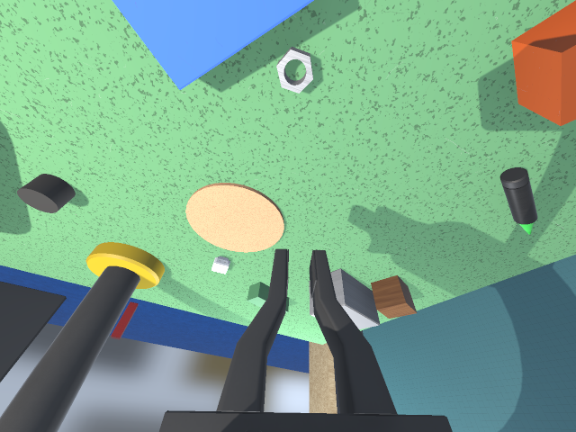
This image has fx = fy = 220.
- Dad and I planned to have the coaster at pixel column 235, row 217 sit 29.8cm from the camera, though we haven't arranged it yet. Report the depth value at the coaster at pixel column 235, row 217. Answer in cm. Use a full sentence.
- The coaster at pixel column 235, row 217 sits 22.6cm from the camera.
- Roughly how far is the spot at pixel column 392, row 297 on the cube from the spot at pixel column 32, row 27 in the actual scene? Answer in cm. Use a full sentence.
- Between the spot at pixel column 392, row 297 on the cube and the spot at pixel column 32, row 27, the distance is 38.5cm.
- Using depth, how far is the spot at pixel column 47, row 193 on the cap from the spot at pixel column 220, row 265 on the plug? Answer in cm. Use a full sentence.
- In the real scene, the spot at pixel column 47, row 193 on the cap and the spot at pixel column 220, row 265 on the plug are separated by 17.7cm, point to point.
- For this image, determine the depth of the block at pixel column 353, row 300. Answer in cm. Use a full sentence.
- The distance from the camera to the block at pixel column 353, row 300 is 27.2cm.
